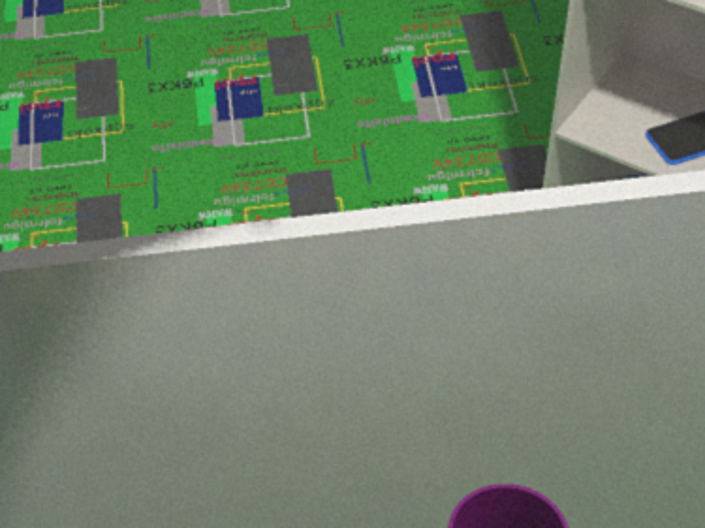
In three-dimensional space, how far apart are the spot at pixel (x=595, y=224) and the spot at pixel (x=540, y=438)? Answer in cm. about 28.6cm
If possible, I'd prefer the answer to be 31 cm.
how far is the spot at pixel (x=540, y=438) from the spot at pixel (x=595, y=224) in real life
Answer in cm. about 28.6cm
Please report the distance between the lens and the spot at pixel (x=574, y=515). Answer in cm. about 135.4cm
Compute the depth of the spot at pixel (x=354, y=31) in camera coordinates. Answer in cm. about 249.9cm
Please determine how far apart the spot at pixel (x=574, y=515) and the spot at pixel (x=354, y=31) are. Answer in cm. about 135.2cm
